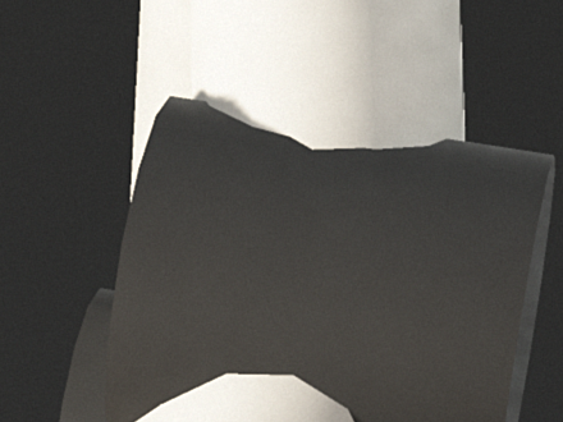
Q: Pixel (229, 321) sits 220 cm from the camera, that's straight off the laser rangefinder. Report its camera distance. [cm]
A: 220 cm from the camera.
